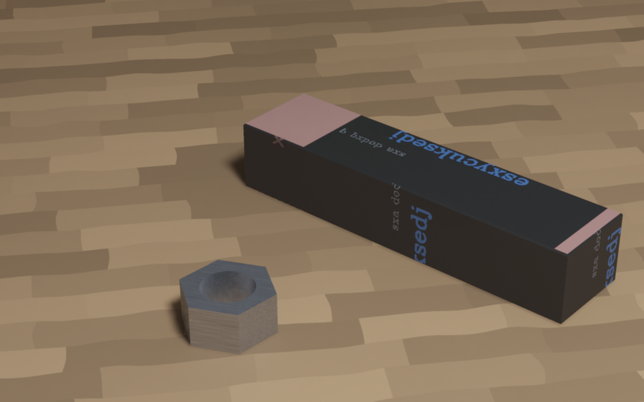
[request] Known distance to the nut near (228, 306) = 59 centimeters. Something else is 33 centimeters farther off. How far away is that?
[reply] 92 centimeters
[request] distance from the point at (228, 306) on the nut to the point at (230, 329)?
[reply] About 0.9 centimeters
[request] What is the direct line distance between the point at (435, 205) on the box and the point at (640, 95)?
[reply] About 22.6 centimeters
